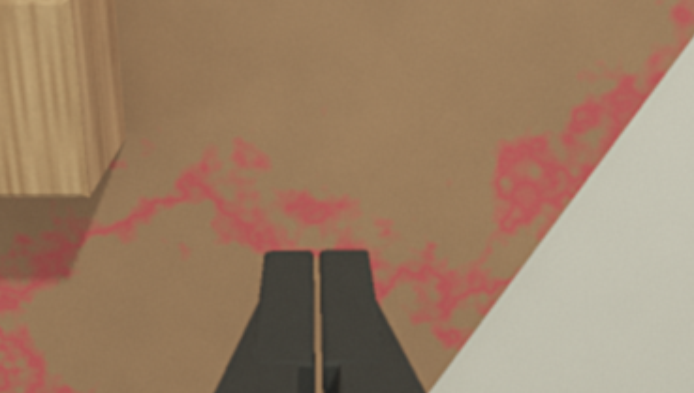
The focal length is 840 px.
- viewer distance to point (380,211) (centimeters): 23
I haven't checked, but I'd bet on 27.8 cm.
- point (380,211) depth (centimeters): 23
